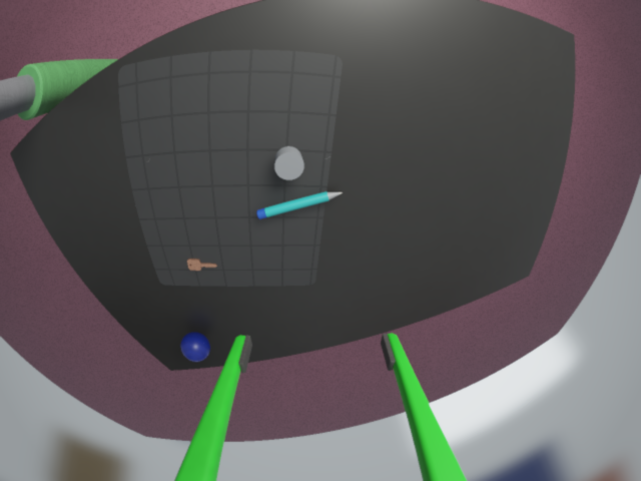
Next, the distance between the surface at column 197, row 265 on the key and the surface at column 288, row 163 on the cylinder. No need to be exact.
0.24 metres.
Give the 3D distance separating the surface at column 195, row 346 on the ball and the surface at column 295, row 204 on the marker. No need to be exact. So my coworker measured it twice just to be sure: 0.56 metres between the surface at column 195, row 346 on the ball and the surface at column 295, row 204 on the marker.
0.56 metres.
